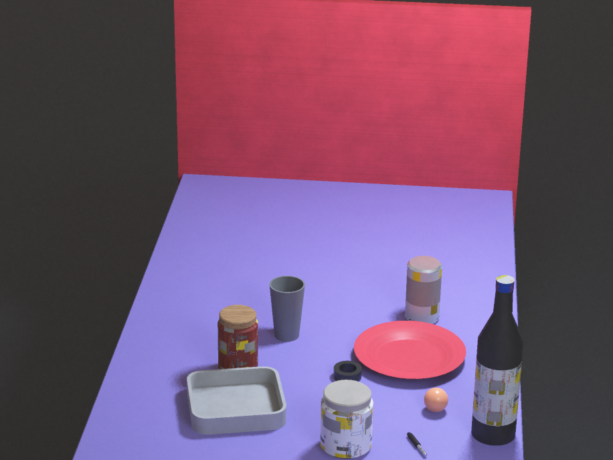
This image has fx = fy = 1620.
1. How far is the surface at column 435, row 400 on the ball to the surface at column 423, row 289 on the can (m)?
Approximately 0.31 m
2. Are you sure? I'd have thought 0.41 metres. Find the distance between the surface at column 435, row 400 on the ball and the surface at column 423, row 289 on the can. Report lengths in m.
Approximately 0.31 m
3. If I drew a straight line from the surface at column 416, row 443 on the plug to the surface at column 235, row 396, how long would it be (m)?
Approximately 0.35 m
